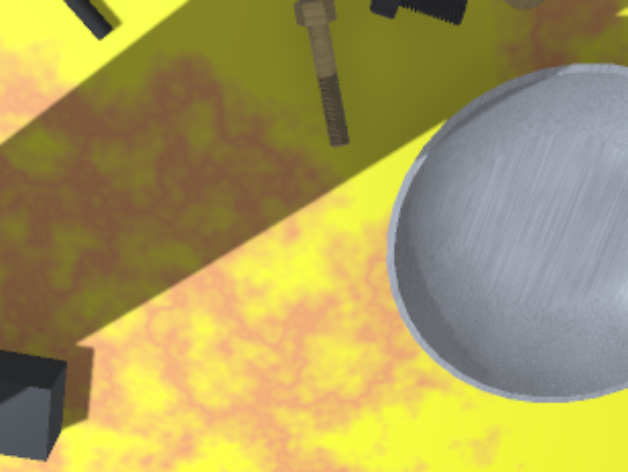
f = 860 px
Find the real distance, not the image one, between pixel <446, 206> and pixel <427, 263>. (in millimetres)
24 millimeters

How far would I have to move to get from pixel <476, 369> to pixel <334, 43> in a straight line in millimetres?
141 millimeters

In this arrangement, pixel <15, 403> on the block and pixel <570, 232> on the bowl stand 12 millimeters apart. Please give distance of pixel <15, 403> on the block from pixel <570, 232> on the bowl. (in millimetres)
Roughly 240 millimeters. The 12 millimeters figure must have the wrong number or unit.

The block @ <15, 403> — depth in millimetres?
368 millimeters

